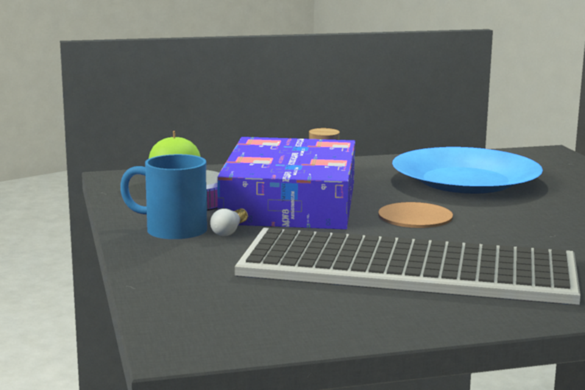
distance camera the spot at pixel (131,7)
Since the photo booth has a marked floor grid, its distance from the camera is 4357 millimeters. The answer is 4357 millimeters.
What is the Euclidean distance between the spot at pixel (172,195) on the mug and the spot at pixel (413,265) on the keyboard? 264 millimeters
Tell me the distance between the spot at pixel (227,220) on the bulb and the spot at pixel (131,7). I get 3420 millimeters.
